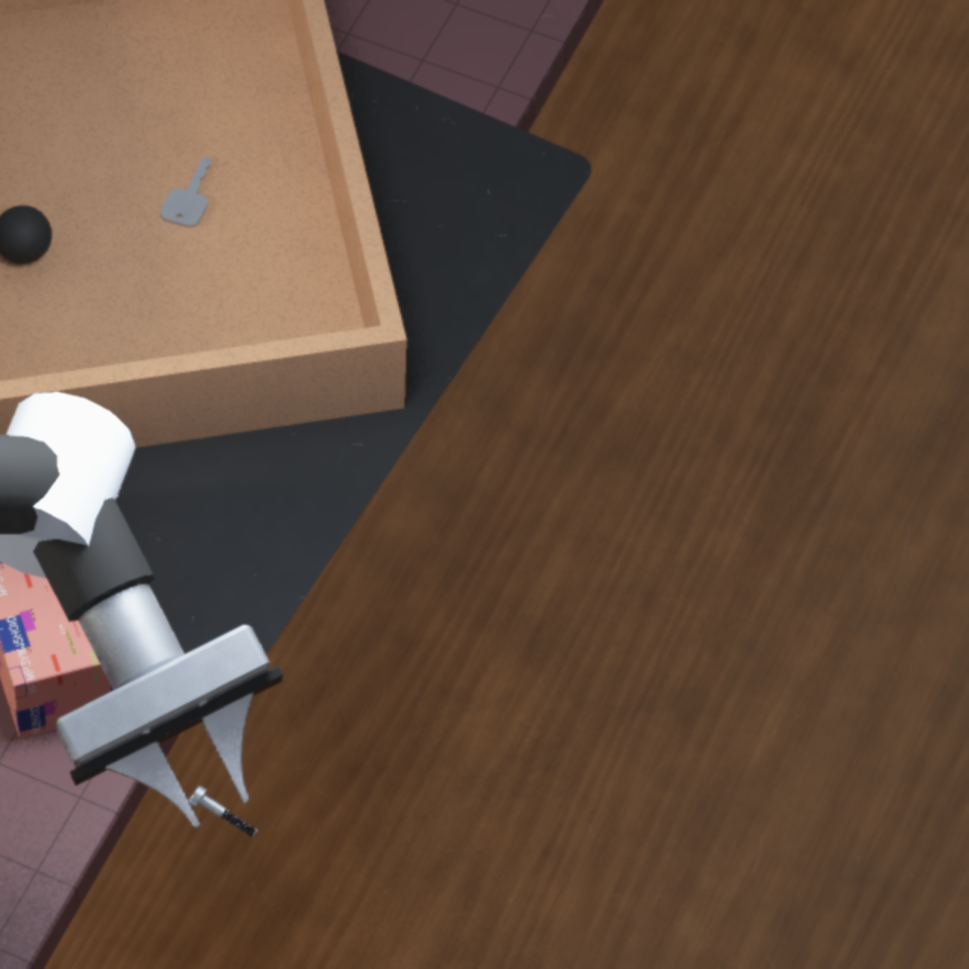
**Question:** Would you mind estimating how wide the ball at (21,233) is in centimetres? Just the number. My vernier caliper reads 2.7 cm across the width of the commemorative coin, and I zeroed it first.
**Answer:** 4

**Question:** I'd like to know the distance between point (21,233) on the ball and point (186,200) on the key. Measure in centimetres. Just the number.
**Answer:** 13

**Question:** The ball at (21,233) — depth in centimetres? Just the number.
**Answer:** 277

